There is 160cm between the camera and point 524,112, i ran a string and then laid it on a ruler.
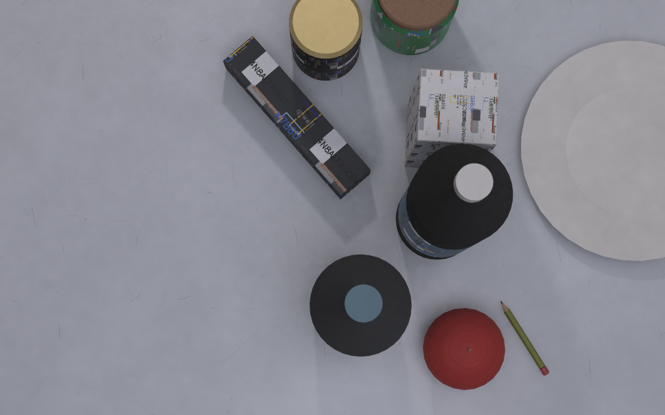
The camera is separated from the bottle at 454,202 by 121cm.
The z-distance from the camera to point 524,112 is 160cm.
